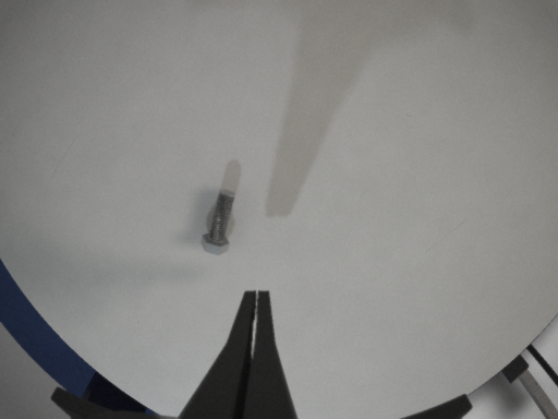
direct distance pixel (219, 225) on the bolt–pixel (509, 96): 8 inches.
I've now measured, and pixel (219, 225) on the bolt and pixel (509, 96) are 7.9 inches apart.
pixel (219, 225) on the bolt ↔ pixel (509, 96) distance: 7.9 inches.
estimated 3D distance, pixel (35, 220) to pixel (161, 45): 6.1 inches.
